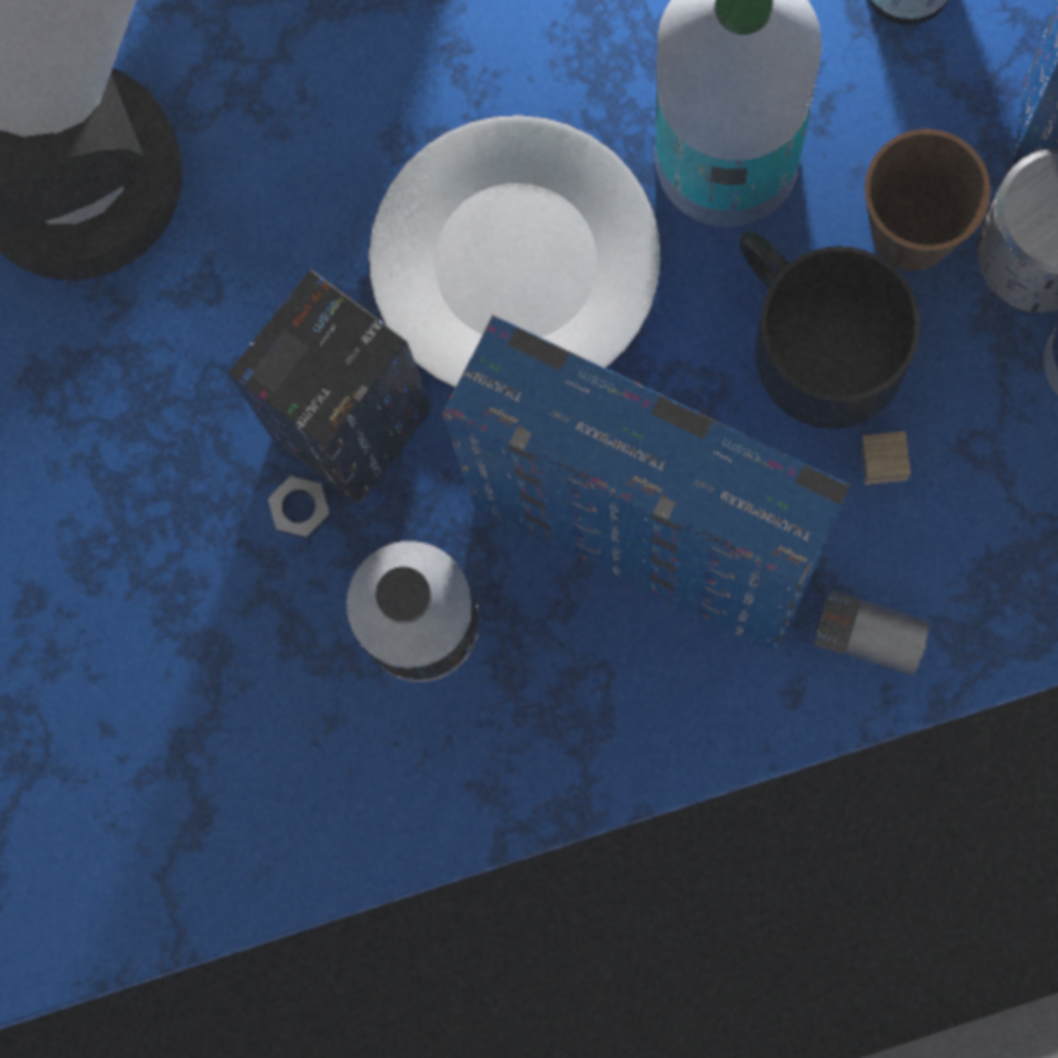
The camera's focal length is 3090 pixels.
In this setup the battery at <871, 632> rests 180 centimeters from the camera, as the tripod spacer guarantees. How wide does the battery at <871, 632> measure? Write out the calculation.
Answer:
Distance: about 180.0 cm (as stated)
Edges: (864, 658), (880, 607)
Size in the image = sqrt((880 - 864)^2 + (658 - 607)^2) = 53 px
Physical size = distance * size in the image / focal length = 180.0 * 53 / 3090 = 3.1 cm
